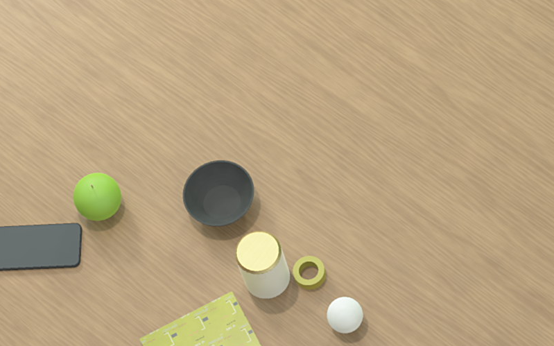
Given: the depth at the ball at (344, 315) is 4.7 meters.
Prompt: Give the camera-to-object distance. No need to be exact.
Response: Depth: 4.7 meters.

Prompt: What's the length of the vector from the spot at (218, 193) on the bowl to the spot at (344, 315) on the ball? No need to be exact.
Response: It comes to 0.4 meters.

